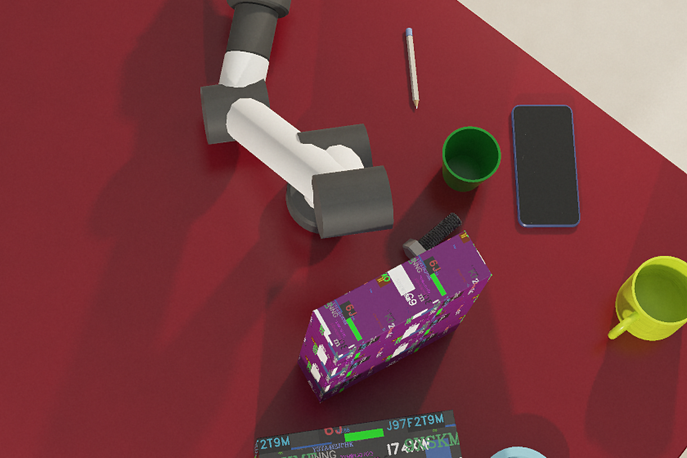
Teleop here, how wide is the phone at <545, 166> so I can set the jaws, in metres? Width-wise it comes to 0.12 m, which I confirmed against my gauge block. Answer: 0.12 m
